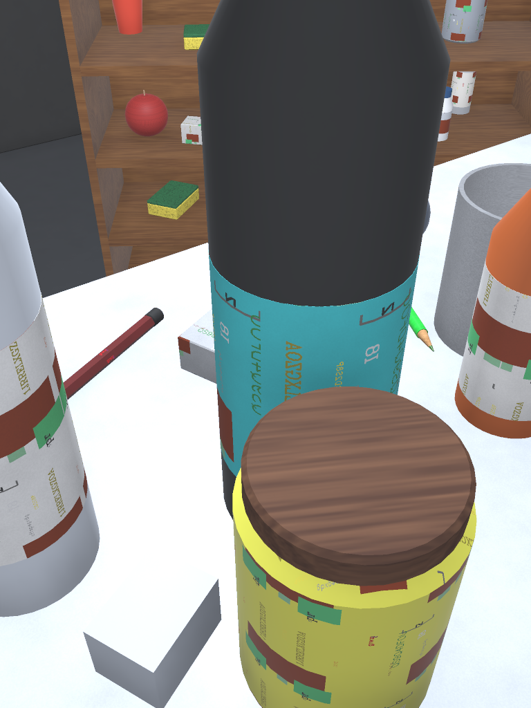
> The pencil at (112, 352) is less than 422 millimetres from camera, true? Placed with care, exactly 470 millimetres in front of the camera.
No
